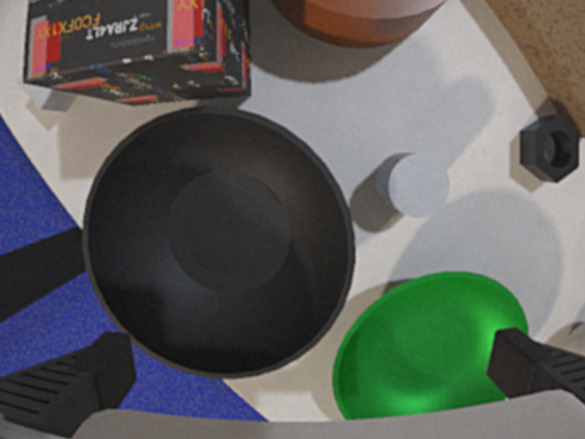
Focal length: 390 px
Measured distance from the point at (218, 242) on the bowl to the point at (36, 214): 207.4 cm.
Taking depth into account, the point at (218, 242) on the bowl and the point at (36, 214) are 207.4 cm apart.
